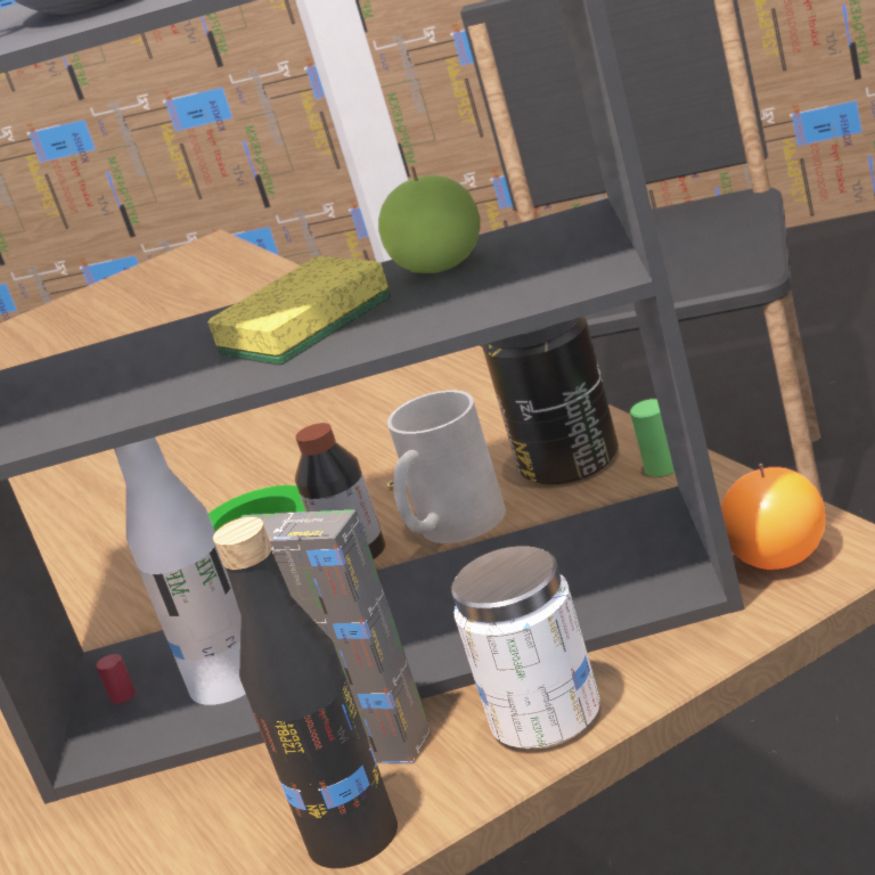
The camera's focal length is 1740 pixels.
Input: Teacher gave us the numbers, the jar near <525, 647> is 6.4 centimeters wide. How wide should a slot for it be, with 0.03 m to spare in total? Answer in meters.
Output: 0.094 m
